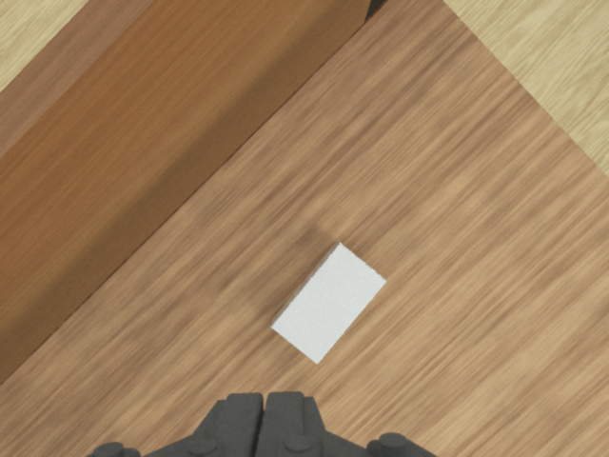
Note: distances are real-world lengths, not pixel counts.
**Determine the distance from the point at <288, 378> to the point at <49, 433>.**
8.4 in

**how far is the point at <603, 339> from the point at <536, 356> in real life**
2.3 in

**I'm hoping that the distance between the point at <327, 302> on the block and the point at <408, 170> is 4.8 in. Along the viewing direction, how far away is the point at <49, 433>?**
15.2 in

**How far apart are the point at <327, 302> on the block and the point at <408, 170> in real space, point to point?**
5 in

